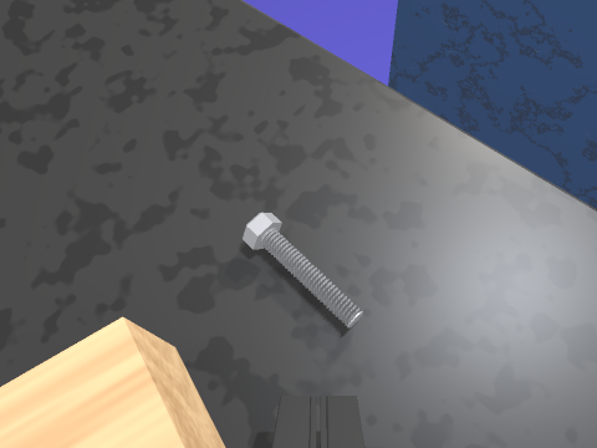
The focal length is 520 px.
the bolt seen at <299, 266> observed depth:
136 mm
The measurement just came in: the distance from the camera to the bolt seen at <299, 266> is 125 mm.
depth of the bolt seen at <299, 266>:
125 mm
